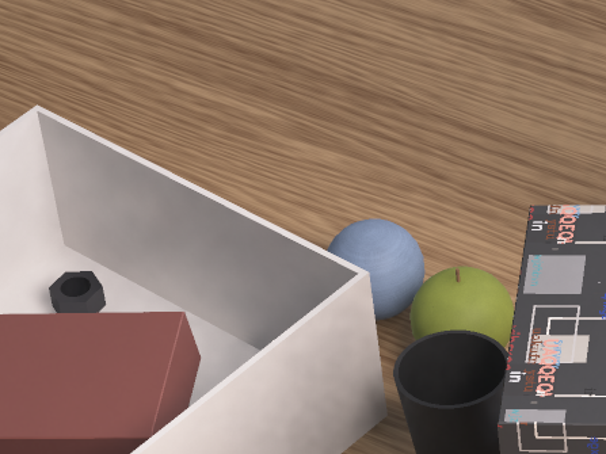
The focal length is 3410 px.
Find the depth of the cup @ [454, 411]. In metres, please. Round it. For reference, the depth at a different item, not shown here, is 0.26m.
2.1
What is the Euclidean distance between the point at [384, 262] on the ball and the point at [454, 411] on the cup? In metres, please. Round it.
0.2
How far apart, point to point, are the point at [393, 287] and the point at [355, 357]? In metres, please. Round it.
0.1
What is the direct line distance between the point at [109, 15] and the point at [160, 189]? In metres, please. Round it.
0.4
